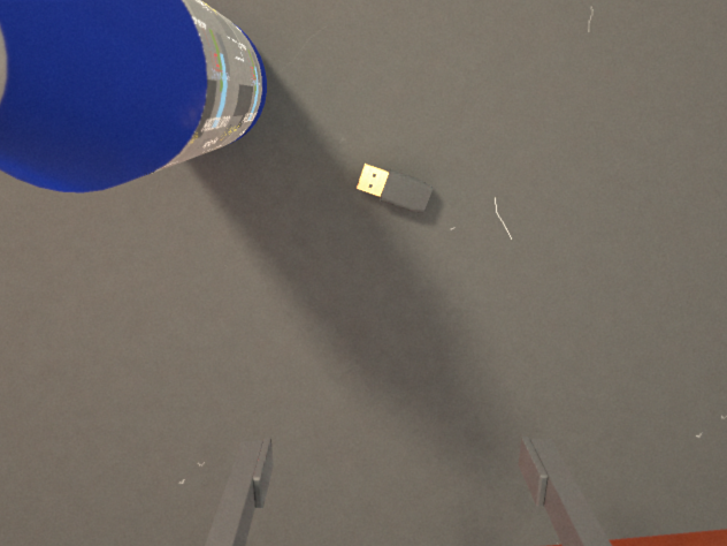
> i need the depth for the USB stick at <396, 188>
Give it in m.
The depth of the USB stick at <396, 188> is 0.24 meters.
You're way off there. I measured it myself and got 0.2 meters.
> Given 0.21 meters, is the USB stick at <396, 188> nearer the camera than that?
Yes.
